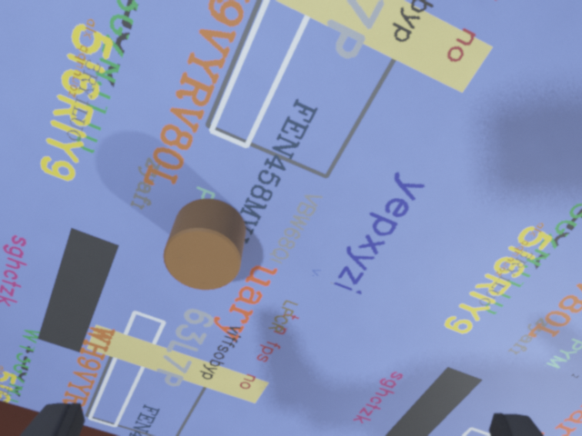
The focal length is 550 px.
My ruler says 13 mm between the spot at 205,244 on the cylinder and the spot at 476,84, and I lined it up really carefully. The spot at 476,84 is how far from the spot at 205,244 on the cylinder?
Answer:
13 mm can't be right. It looks like about 12.9cm.
